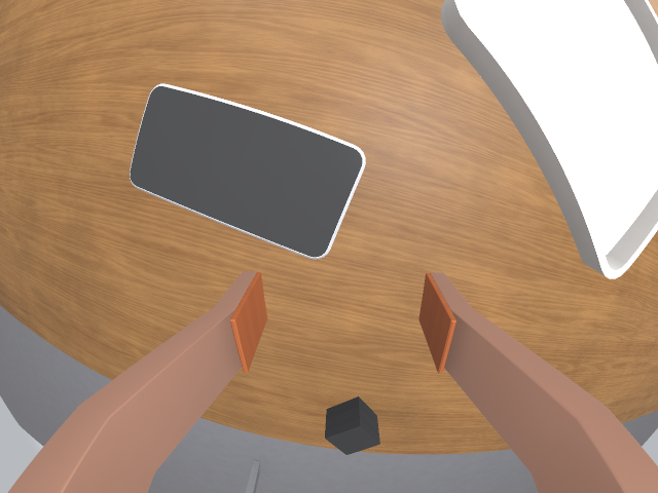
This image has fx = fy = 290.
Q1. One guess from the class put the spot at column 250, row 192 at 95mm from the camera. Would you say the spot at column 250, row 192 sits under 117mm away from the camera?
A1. no

